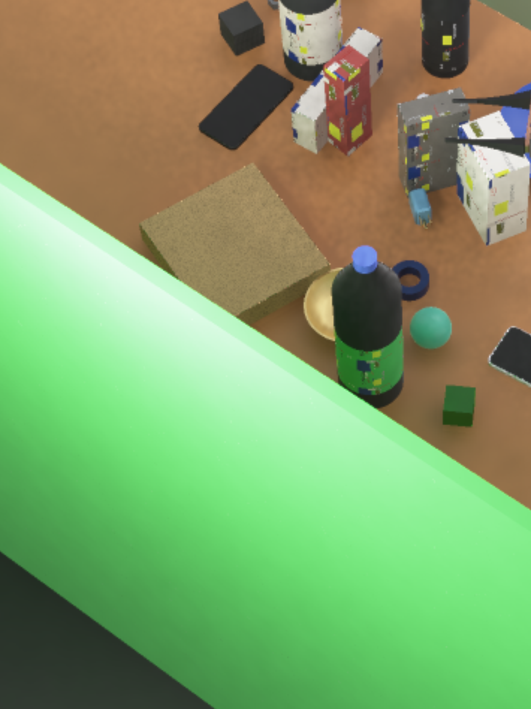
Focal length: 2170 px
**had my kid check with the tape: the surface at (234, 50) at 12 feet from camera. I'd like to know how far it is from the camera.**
12 feet

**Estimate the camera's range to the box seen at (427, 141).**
11.1 feet

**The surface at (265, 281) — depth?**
11.1 feet

